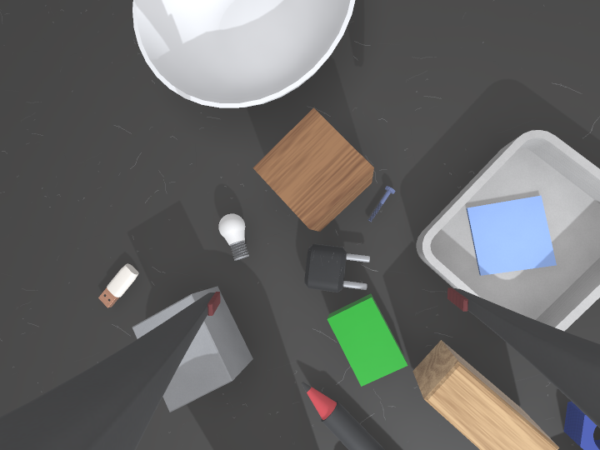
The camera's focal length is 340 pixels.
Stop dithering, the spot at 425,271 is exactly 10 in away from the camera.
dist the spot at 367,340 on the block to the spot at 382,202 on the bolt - 4 in
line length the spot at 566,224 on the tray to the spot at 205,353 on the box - 10 in
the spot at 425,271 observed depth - 10 in
